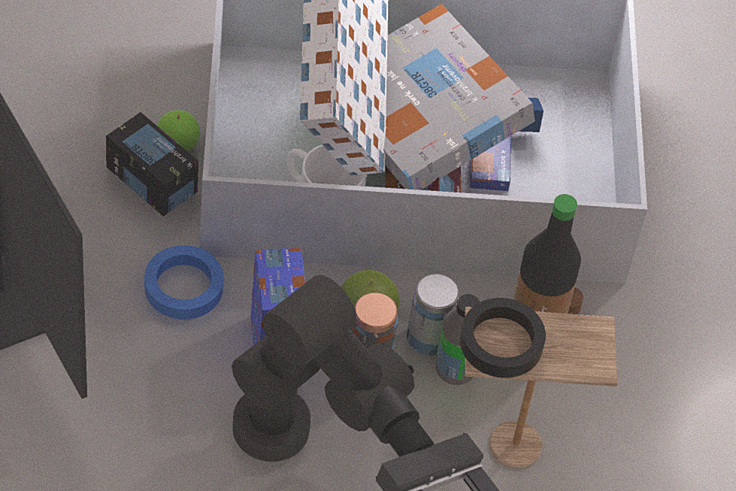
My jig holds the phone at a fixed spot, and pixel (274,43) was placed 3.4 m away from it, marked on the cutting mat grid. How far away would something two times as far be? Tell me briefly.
Going by the figure you gave, it's 6.8 m.
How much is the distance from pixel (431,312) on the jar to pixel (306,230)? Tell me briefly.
I get 0.22 m.
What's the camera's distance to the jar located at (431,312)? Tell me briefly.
The camera is 3.02 m from the jar located at (431,312).
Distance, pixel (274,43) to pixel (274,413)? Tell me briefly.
Straight line: 0.7 m.
